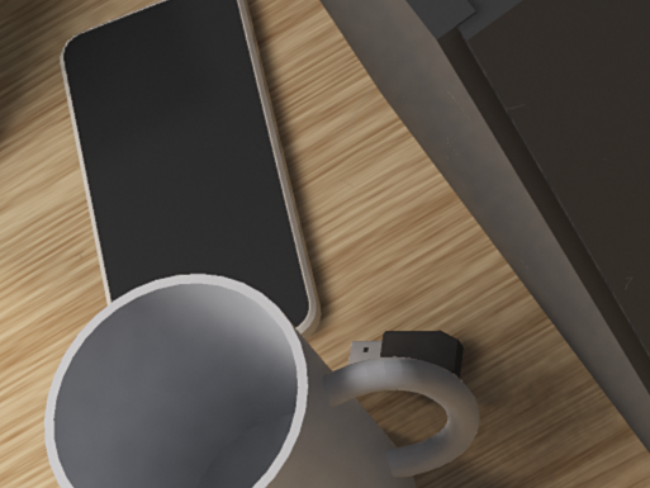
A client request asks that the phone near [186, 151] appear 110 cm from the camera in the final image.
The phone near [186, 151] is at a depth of 97.2 cm.
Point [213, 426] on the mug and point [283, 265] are 6.6 cm apart.
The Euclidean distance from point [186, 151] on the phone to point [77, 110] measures 5 cm.
